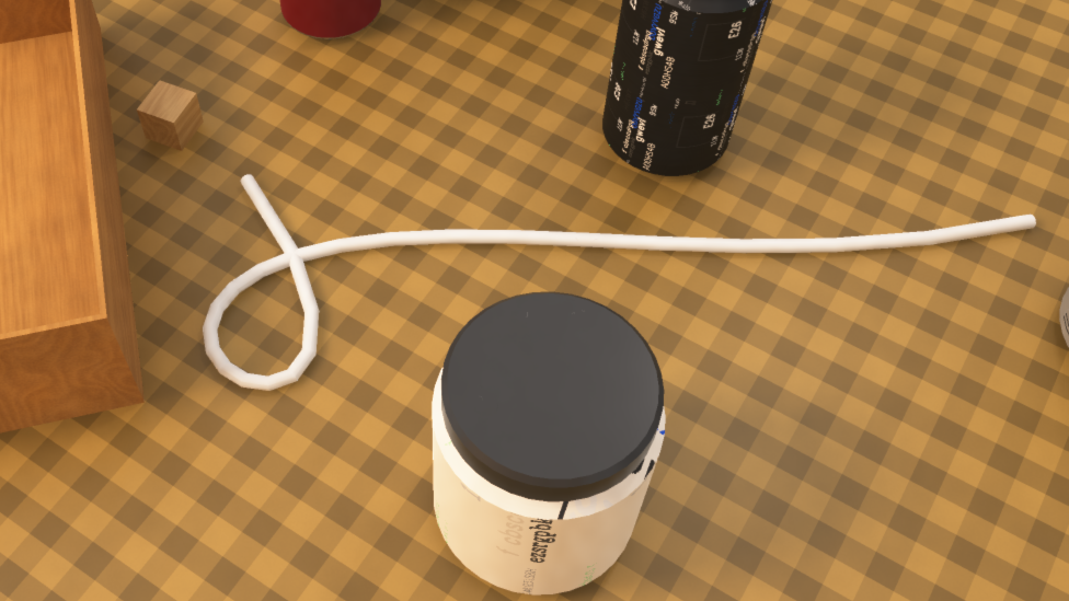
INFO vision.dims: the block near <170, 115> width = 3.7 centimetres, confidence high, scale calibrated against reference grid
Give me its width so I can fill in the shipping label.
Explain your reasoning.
True span ≈ 3.7 cm (given)
Answer: 3.7 cm
